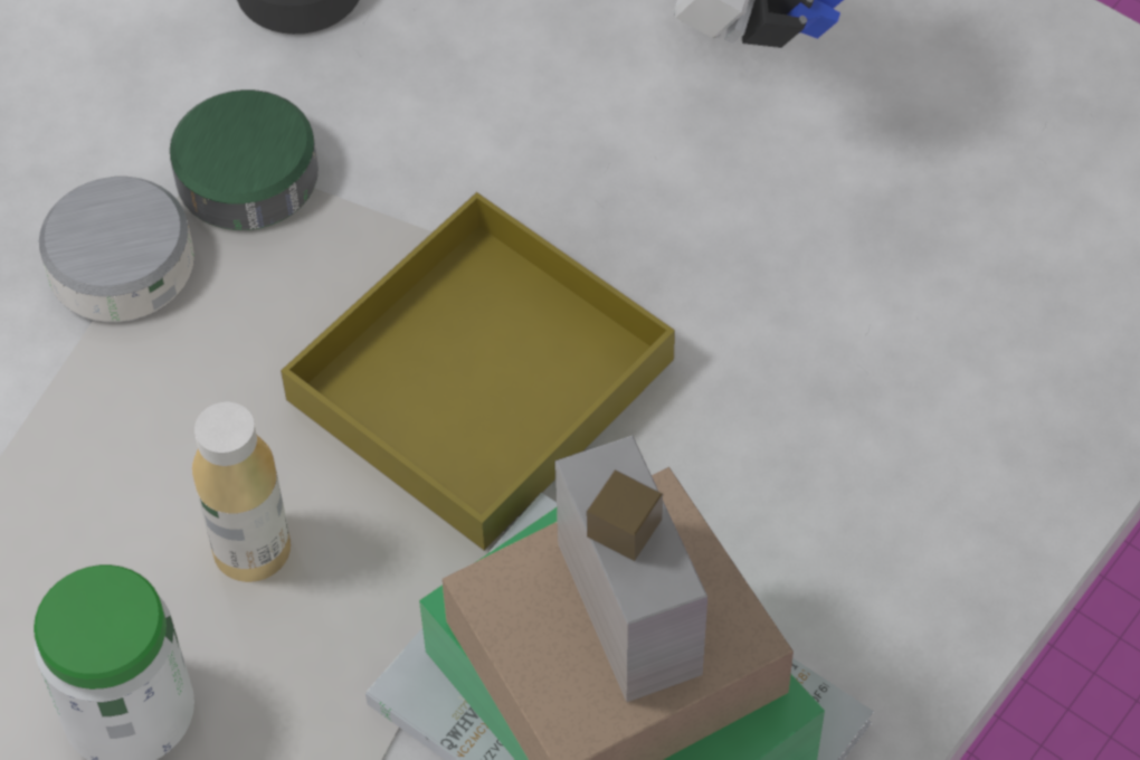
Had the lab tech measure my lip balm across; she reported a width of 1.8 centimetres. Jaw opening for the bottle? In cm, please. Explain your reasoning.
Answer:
Distance from the camera ≈ 134.5 cm
Opposite edges: (199, 500), (279, 482)
Span in pixels = √((279 - 199)² + (500 - 482)²) = 82 px
Focal length ≈ 2610 px
True span = distance from the camera · span in pixels / focal length = 134.5 · 82 / 2610 = 4.2 cm
